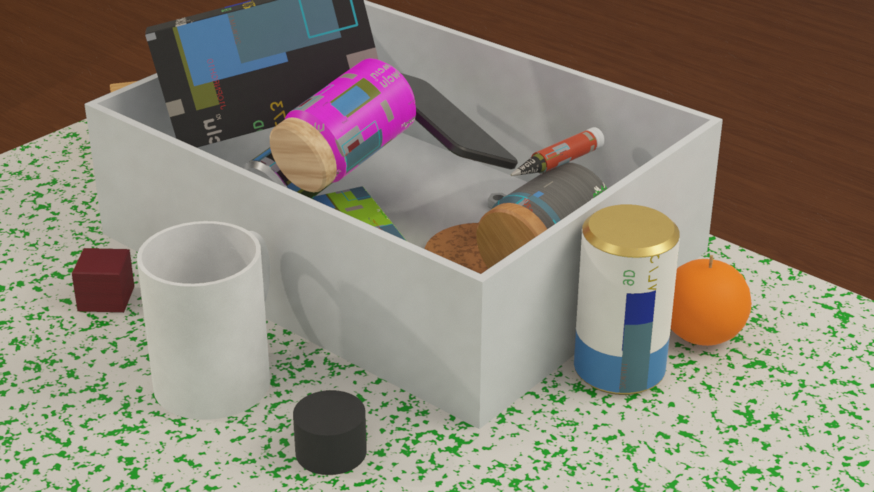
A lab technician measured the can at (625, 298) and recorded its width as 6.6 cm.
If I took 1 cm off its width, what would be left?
5.6 cm
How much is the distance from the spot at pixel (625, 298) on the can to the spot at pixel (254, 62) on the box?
~37.5 cm
